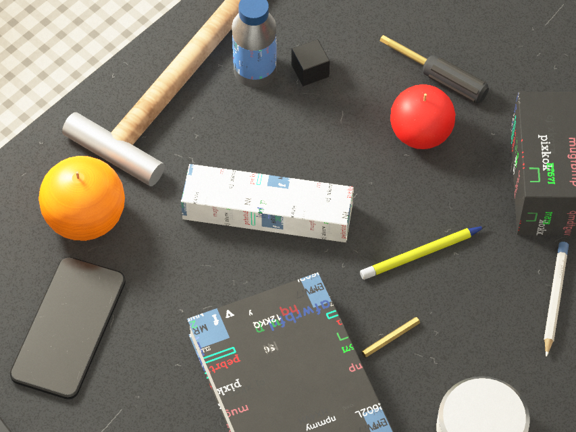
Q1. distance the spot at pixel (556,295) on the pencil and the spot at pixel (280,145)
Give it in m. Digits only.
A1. 0.32

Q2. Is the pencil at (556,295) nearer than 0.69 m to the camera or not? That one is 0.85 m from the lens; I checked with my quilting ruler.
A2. No

